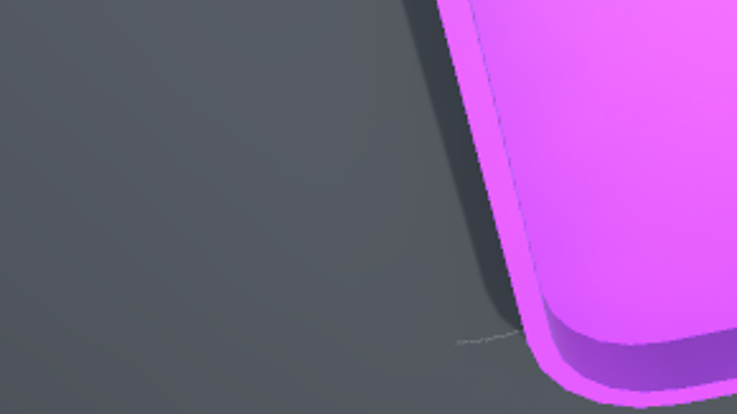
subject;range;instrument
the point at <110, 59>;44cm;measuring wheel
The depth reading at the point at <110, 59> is 44cm.
